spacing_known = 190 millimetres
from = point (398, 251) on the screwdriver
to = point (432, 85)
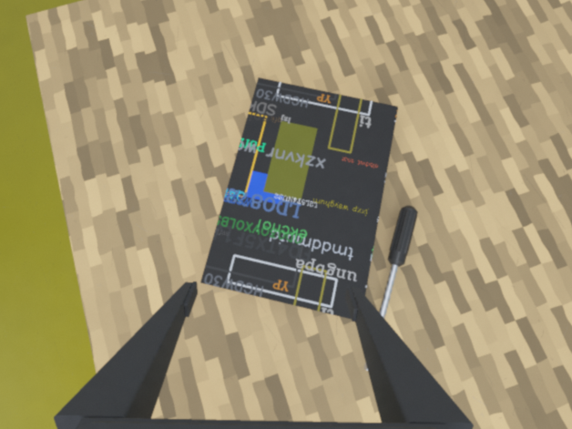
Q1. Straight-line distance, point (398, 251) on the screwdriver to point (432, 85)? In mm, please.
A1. 190 millimetres.

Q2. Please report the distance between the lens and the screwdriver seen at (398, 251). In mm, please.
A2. Approx. 300 millimetres.

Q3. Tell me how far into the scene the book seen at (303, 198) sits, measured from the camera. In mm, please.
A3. Approx. 307 millimetres.

